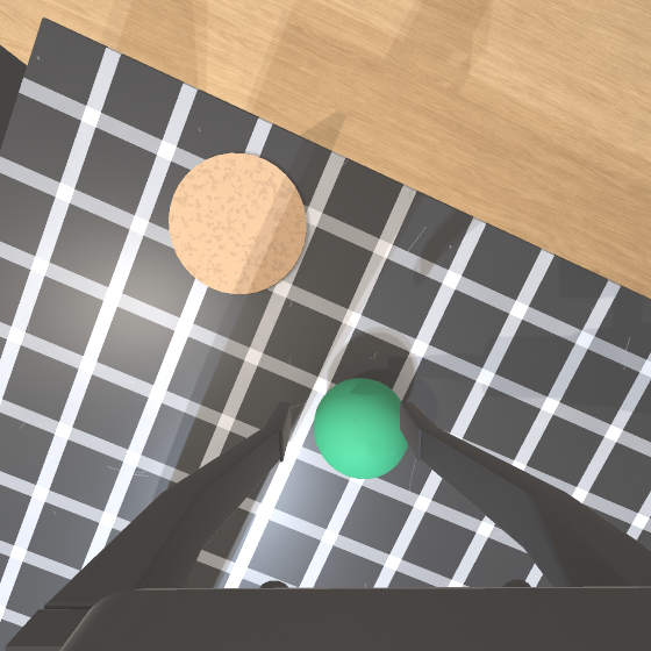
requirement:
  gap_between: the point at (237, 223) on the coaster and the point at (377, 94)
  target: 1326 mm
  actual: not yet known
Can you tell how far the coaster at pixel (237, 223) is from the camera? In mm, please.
229 mm
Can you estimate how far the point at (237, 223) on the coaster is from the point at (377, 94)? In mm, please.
959 mm
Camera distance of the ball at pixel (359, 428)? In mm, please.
183 mm
